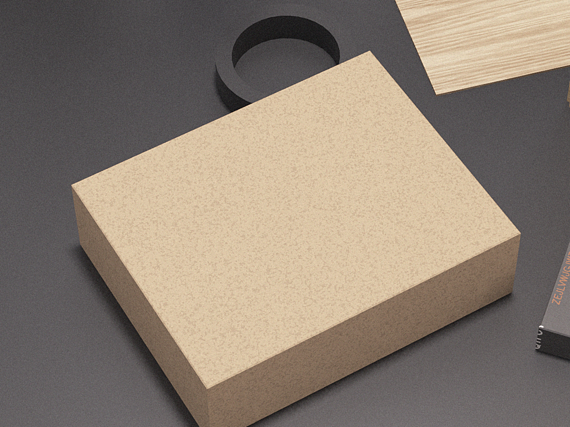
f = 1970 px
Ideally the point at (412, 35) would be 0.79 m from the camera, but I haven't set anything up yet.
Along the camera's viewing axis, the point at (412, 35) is 1.42 m out.
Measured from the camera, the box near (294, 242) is 1.23 m away.
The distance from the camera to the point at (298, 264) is 1.22 m.
